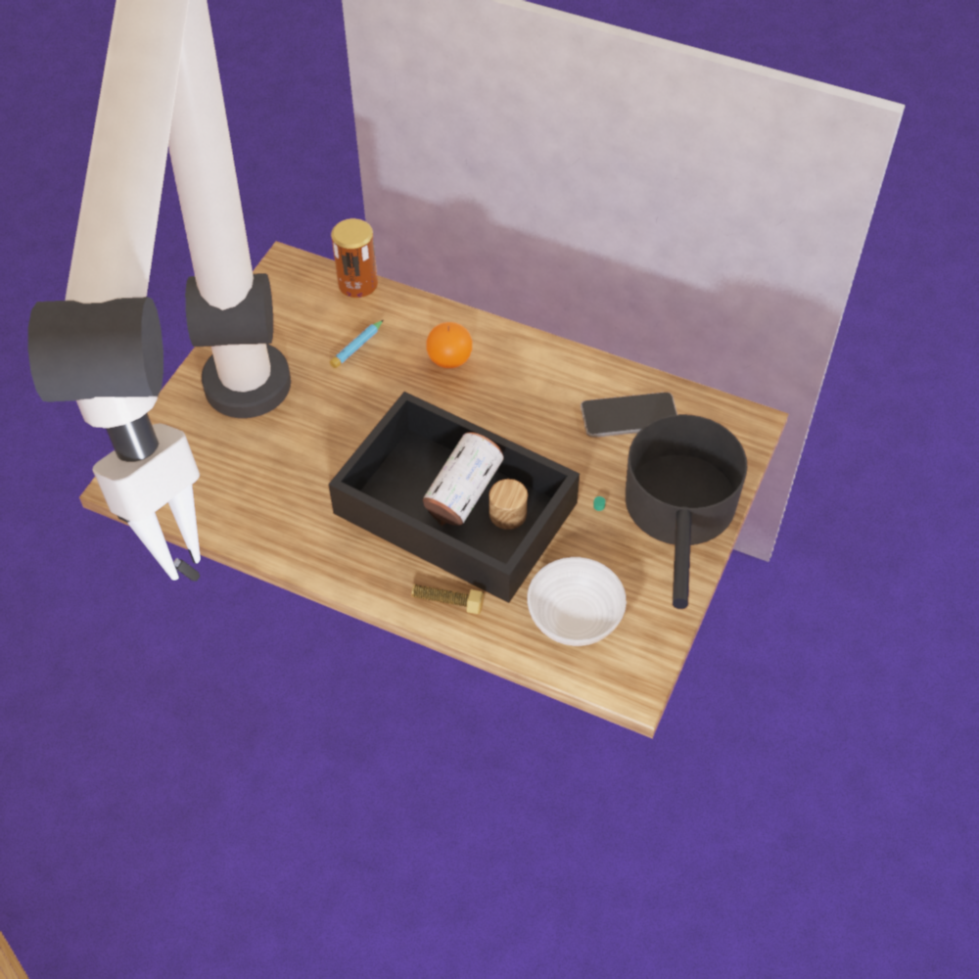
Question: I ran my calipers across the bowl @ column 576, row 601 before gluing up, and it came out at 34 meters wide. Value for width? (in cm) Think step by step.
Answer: 34 meters can't be right, so I'll go by the picture.
Depth ~ 191.4 cm
Endpoints: (528, 601), (625, 601)
Size in pixels = 625 - 528 = 97 px
Focal length ~ 1380 px
True size = depth * size in pixels / focal length = 191.4 * 97 / 1380 = 13.5 cm
